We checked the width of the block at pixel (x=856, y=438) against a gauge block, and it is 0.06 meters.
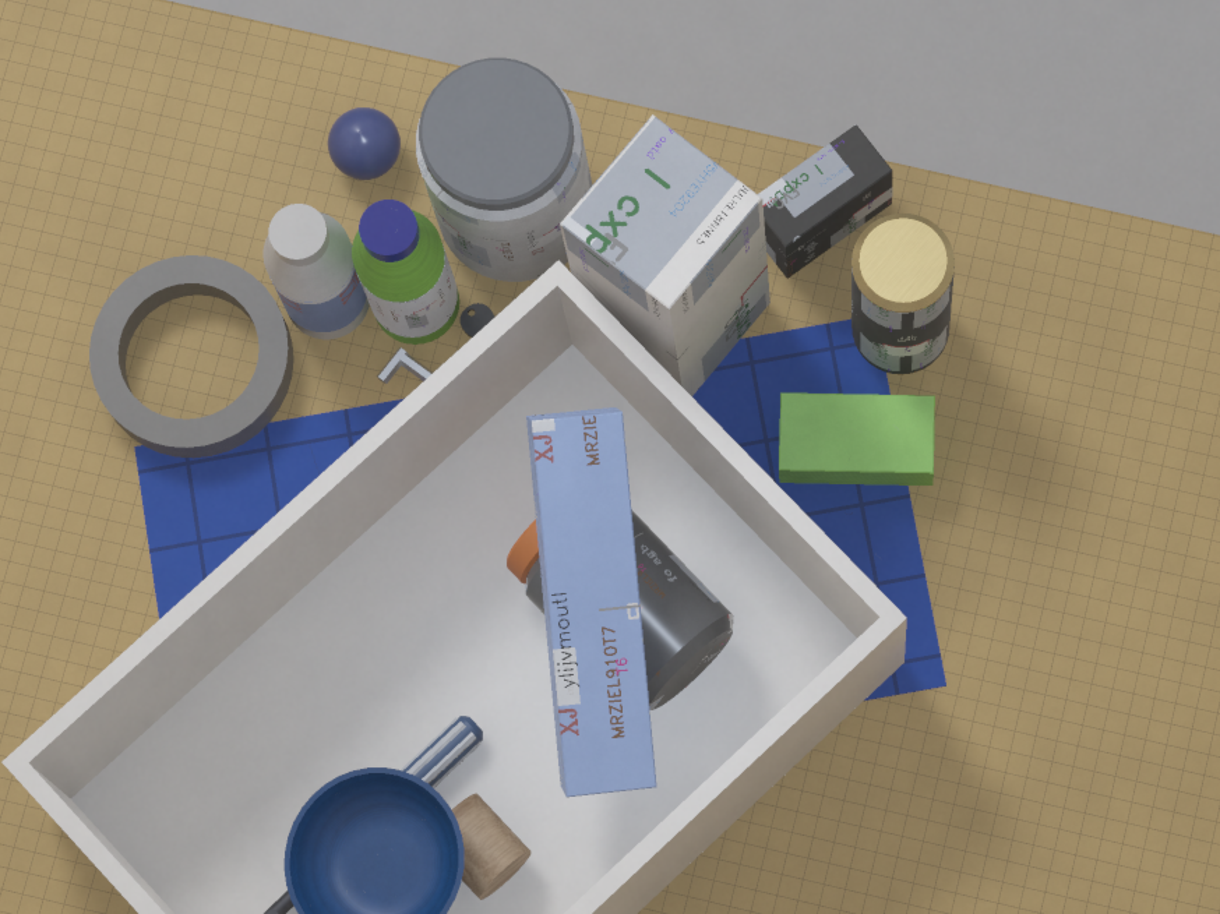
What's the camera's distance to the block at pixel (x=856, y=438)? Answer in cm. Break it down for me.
Physical span ≈ 6.0 cm (given)
Opposite edges: (856, 483), (857, 393)
Span in the image = √((857 − 856)² + (483 − 393)²) = 90 px
Focal length ≈ 4190 px
Distance = focal length × physical span ÷ span in the image = 4190 × 6.0 ÷ 90 = 279.3 cm
